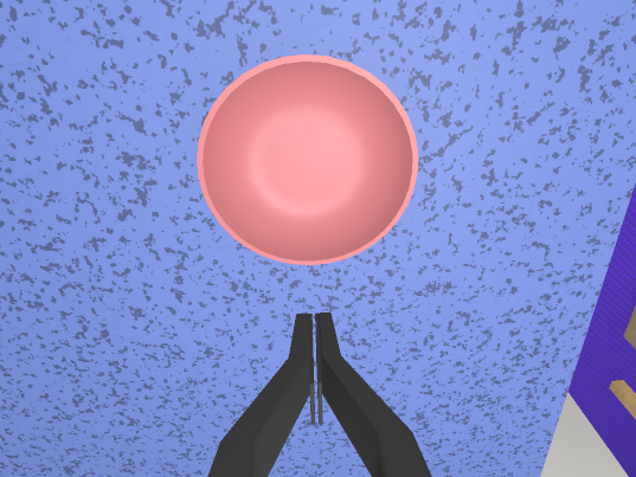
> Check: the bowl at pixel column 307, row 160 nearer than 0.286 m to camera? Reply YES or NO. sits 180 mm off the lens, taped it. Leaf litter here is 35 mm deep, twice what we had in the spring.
YES
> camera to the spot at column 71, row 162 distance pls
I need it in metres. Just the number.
0.18
